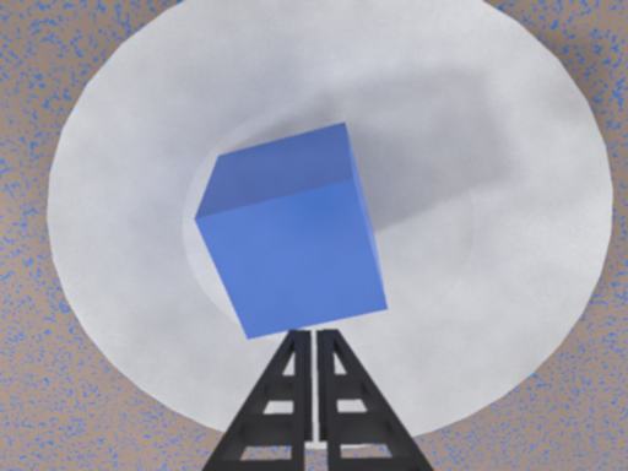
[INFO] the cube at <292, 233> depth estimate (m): 0.16
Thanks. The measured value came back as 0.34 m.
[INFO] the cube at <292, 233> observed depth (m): 0.34
